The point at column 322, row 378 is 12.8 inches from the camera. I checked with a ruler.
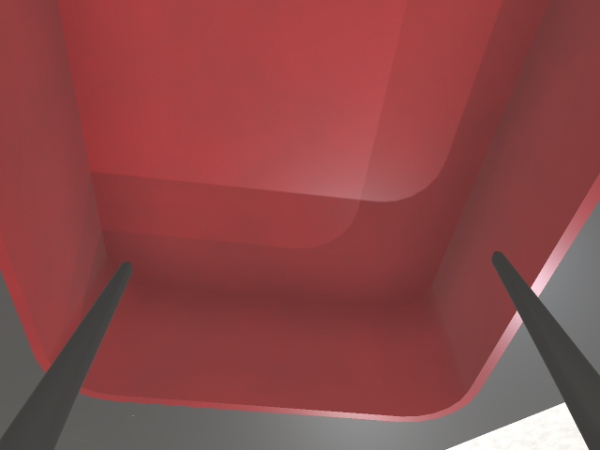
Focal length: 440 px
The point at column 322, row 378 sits 12.8 inches from the camera.
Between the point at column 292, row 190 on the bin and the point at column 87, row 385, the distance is 7.6 inches.
